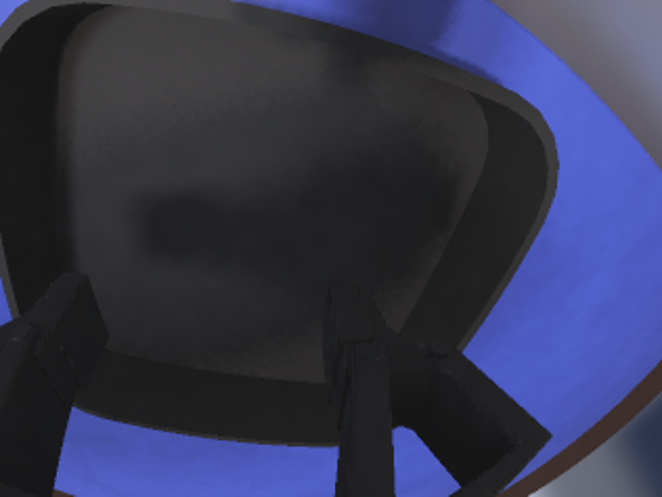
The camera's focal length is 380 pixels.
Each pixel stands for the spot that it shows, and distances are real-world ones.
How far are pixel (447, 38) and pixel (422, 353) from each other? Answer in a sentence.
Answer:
Taking depth into account, pixel (447, 38) and pixel (422, 353) are 12 centimeters apart.
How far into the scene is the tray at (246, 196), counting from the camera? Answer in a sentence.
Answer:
Relative to the camera, the tray at (246, 196) sits at a depth of 16 centimeters.
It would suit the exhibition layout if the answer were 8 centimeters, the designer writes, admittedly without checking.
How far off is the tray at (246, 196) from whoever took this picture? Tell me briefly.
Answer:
The tray at (246, 196) is at a depth of 16 centimeters.
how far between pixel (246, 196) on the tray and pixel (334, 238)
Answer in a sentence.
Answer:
As the crow flies, pixel (246, 196) on the tray to pixel (334, 238) is 5 centimeters.
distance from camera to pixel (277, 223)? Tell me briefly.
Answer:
Pixel (277, 223) is at a depth of 17 centimeters.
